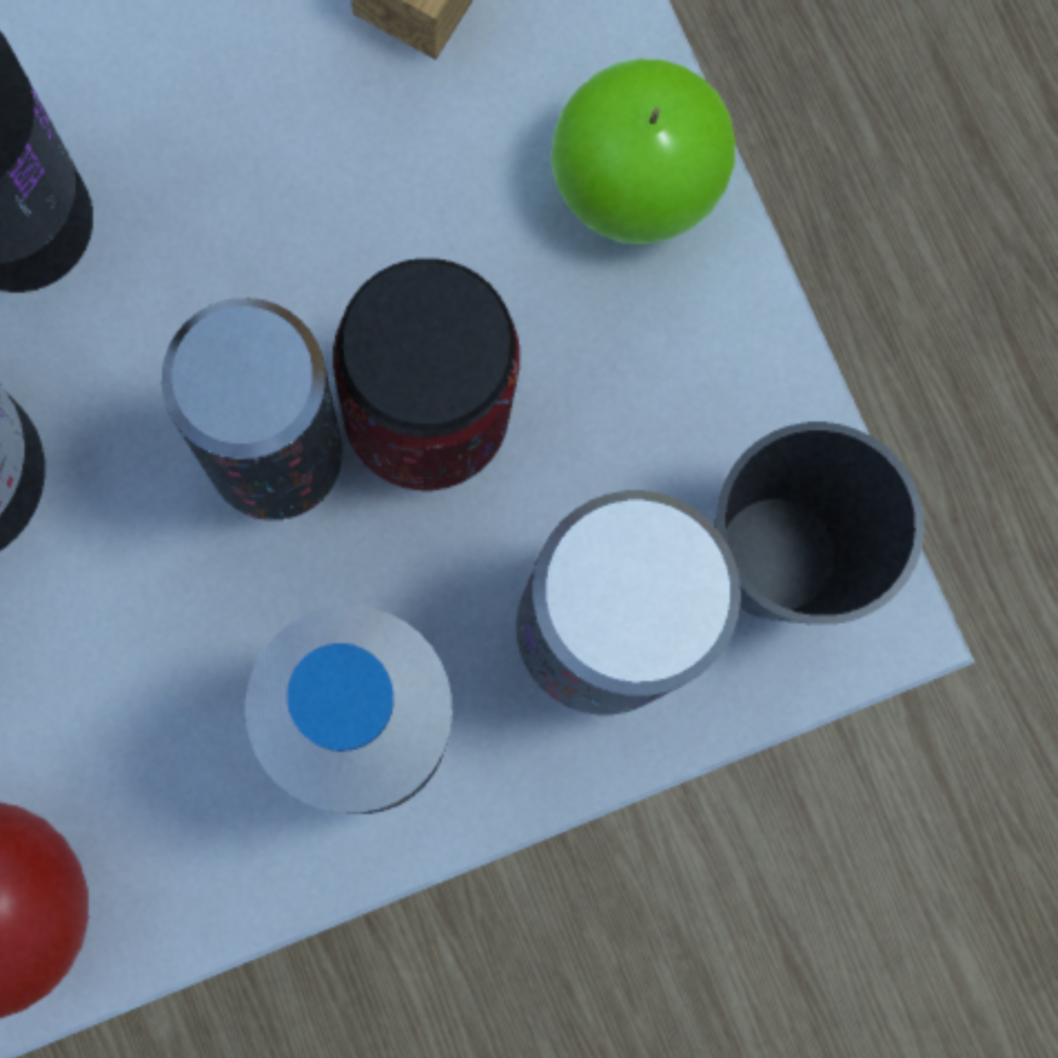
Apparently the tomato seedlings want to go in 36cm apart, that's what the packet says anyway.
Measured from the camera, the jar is 62.3cm away.
